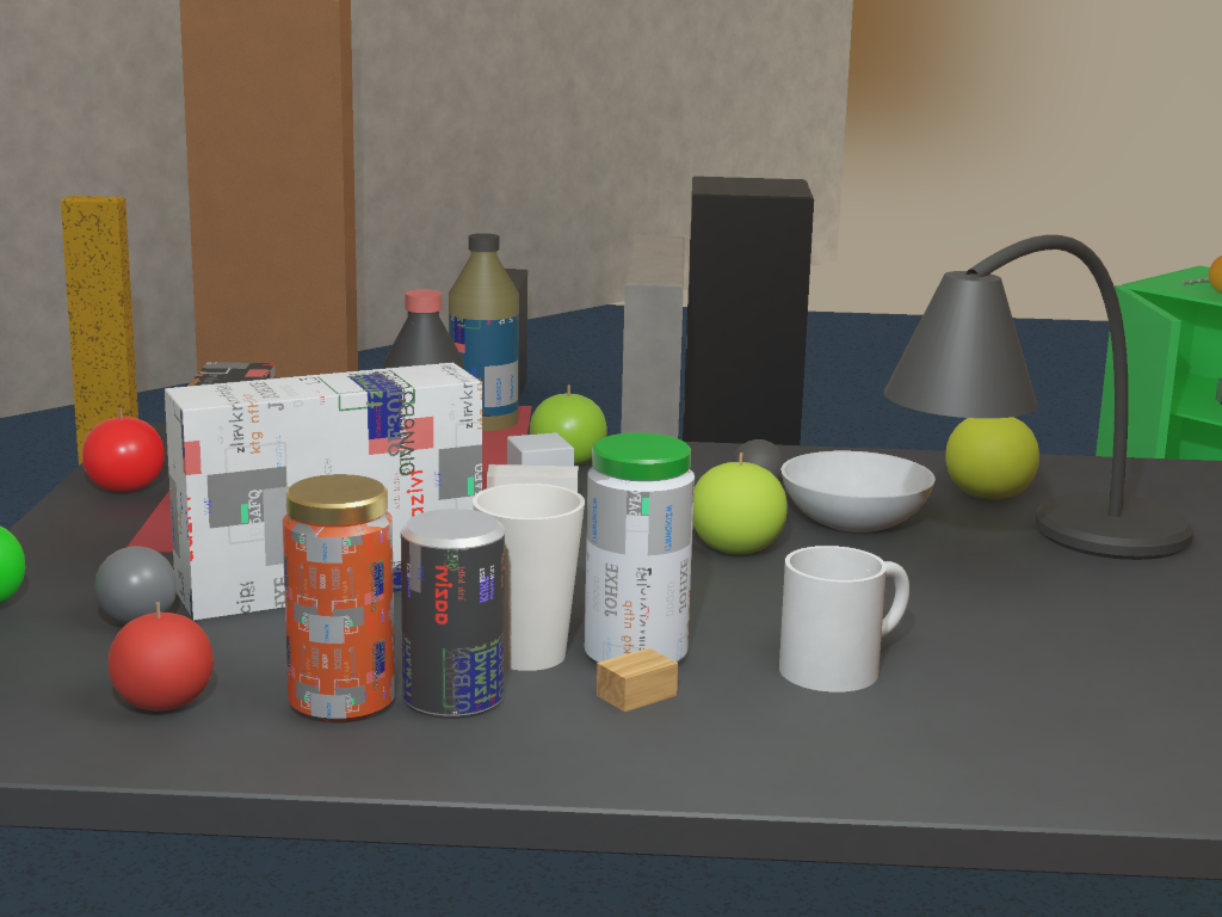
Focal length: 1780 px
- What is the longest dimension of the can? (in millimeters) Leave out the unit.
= 133
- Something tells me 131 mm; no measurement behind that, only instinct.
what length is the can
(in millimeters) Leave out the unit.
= 133
